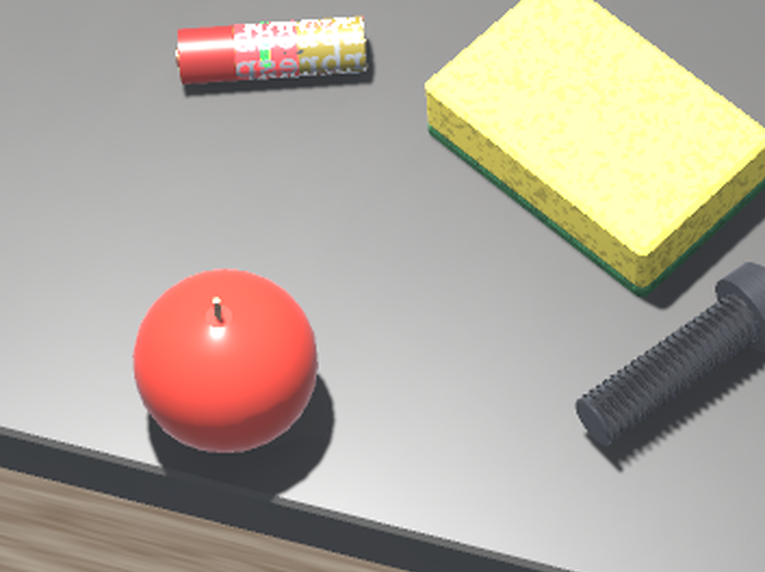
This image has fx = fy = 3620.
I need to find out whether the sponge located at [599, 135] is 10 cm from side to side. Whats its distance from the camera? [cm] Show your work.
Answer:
Real size ≈ 7.6 cm
Endpoints: (533, 215), (660, 53)
Size in the image = √((660 - 533)² + (215 - 53)²) = 206 px
Distance = focal length × real size / size in the image = 3620 × 7.6 / 206 = 133.6 cm
